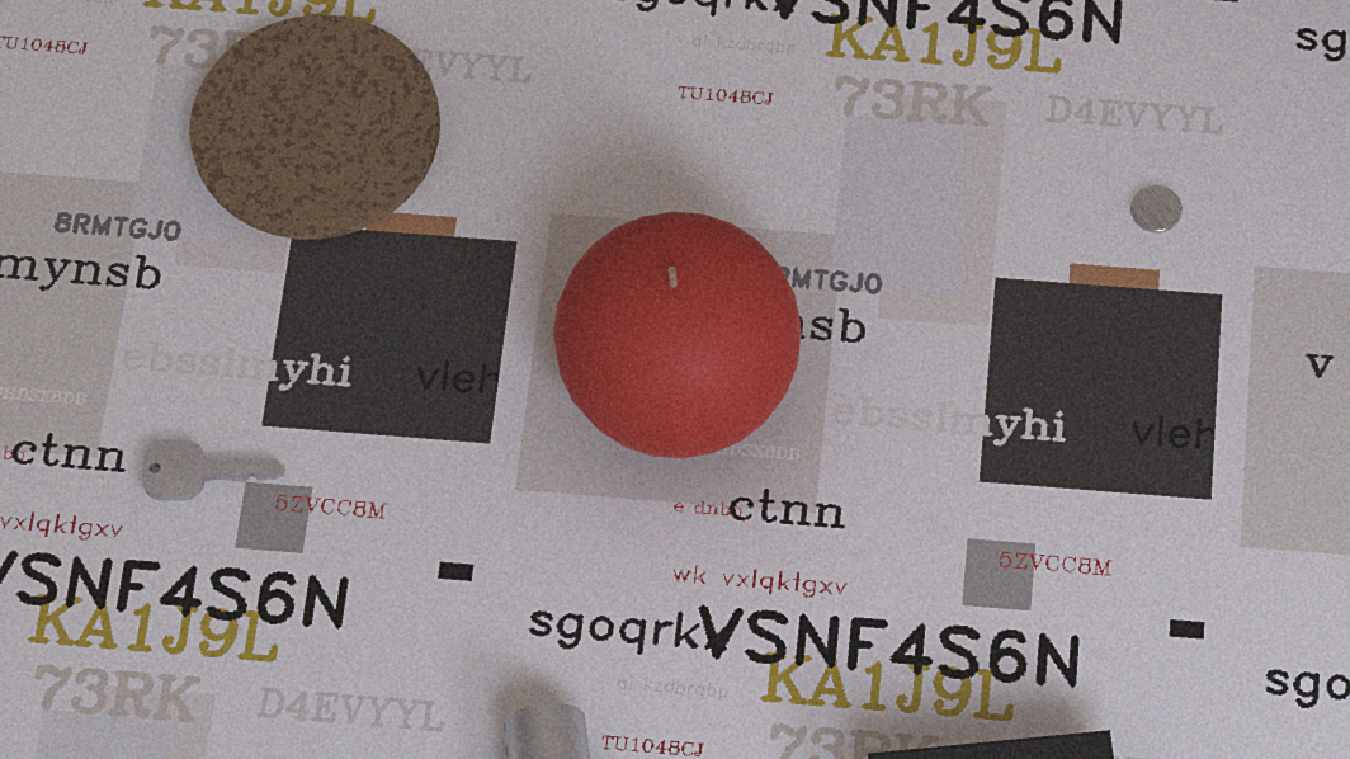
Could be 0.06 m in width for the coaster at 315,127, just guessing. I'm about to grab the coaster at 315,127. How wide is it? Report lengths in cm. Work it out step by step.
Distance ≈ 159.9 cm
Edge pixels: (190, 127), (439, 127)
Size in pixels = 439 - 190 = 249 px
Focal length ≈ 4510 px
Real size = distance * size in pixels / focal length = 159.9 * 249 / 4510 = 8.8 cm
